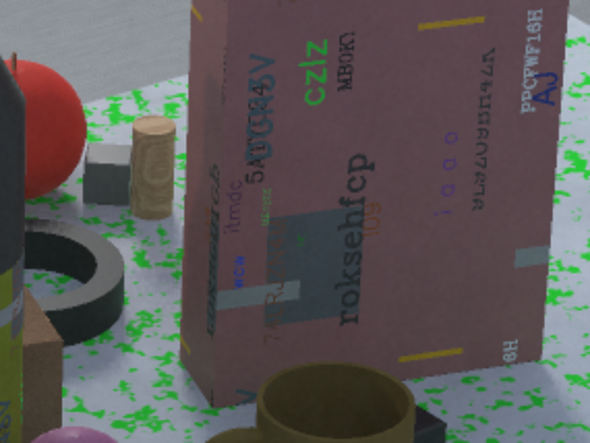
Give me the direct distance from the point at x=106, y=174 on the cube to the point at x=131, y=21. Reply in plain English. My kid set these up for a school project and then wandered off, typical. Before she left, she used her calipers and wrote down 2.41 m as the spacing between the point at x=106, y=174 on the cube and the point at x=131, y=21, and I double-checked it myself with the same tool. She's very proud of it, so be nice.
I get 2.41 m.
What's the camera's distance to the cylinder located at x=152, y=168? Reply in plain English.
That's 2.52 m.
